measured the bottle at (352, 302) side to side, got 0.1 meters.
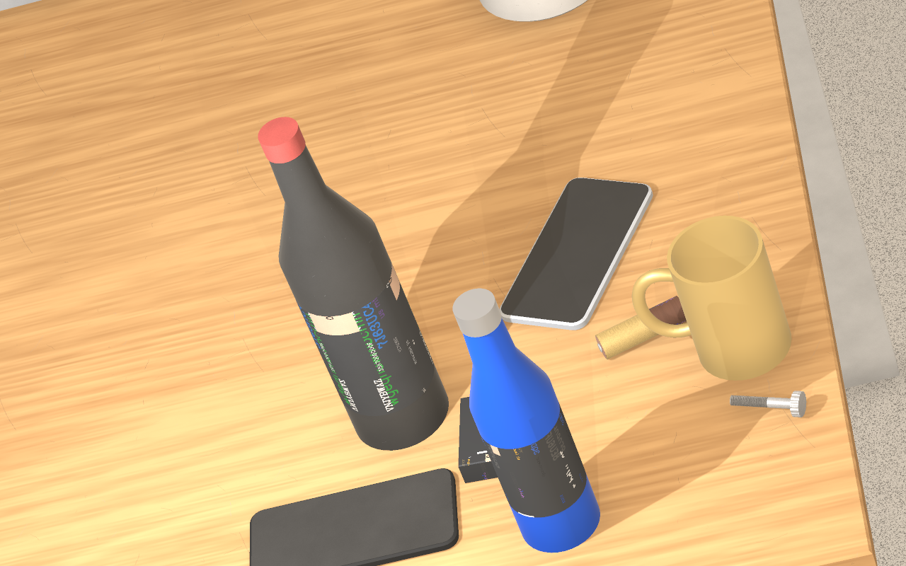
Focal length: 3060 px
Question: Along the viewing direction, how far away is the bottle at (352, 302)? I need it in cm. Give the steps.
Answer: True size ~ 10.0 cm (from the question)
Opposite edges: (296, 302), (391, 262)
Size in pixels = sqrt((391 - 296)**2 + (302 - 262)**2) = 103 px
Depth = focal length * true size / size in pixels = 3060 * 10.0 / 103 = 297.1 cm
